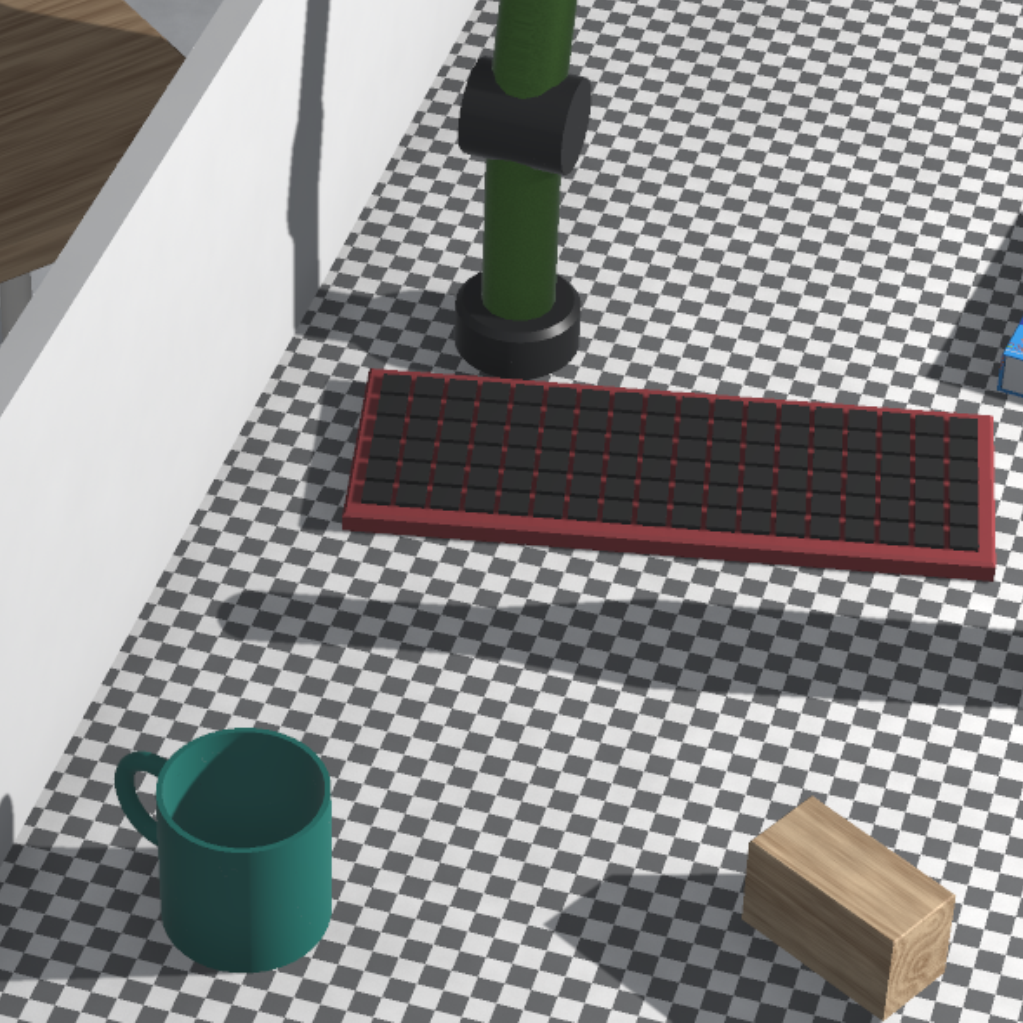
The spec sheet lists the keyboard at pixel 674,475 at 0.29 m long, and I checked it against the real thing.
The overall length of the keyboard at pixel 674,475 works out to 0.29 m.
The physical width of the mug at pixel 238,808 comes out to 0.07 m.
